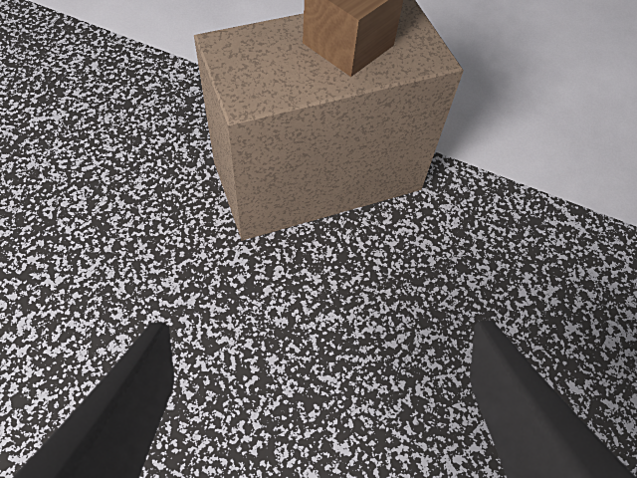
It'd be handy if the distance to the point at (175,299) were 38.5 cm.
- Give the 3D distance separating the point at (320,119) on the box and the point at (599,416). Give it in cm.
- 14.8 cm
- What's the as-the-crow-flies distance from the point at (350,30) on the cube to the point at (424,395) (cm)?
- 13 cm
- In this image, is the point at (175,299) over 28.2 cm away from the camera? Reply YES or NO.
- NO
